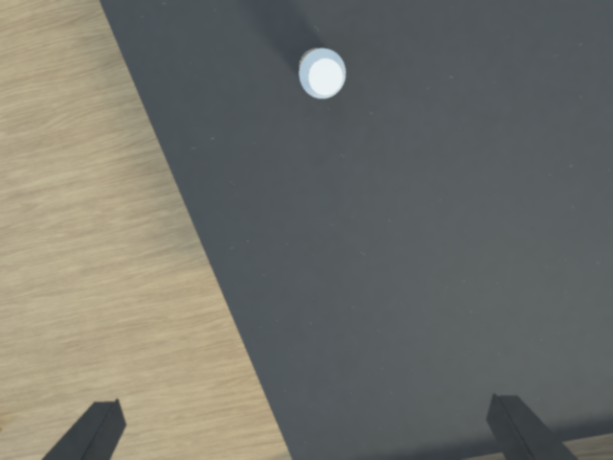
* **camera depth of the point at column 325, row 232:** 0.548 m.
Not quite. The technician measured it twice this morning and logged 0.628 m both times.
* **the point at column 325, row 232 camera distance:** 0.628 m.
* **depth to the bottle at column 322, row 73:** 0.382 m.
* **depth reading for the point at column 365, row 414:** 0.83 m.
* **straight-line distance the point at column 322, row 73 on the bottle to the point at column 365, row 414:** 0.733 m.
